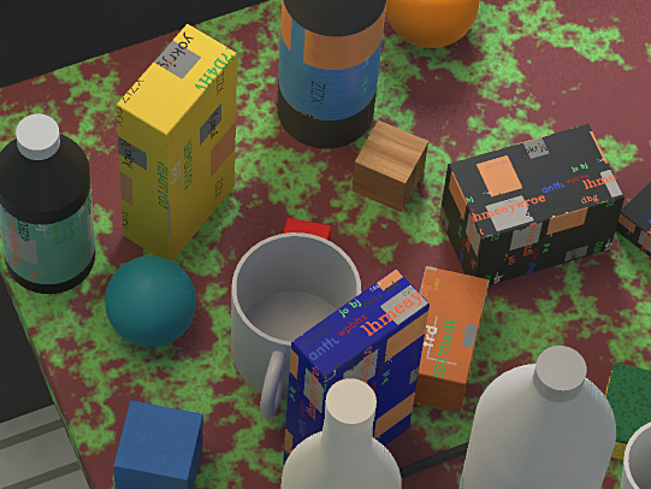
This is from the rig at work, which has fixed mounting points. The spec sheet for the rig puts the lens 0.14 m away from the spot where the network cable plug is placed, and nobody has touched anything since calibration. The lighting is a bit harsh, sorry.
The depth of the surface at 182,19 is 2.1 m.
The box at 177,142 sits 1.7 m from the camera.
